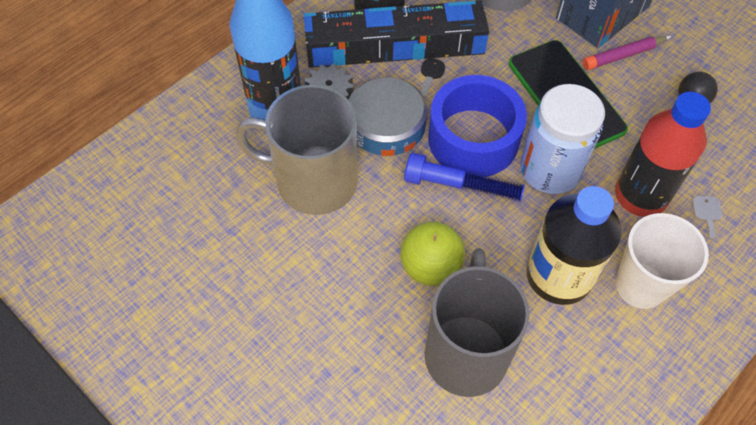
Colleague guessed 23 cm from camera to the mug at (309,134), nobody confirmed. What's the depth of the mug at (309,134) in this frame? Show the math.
Physical span ~ 10.0 cm
Edge pixels: (275, 177), (354, 113)
Apparent span = sqrt((354 - 275)**2 + (177 - 113)**2) = 102 px
Focal length ~ 800 px
Depth = focal length * physical span / apparent span = 800 * 10.0 / 102 = 78.4 cm
